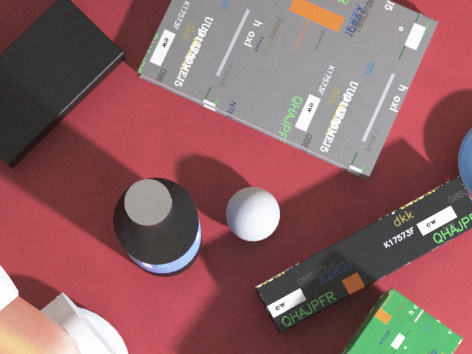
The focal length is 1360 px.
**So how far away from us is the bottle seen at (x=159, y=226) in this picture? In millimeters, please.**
about 890 mm

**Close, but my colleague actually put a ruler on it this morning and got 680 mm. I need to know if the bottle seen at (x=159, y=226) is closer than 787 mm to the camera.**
yes

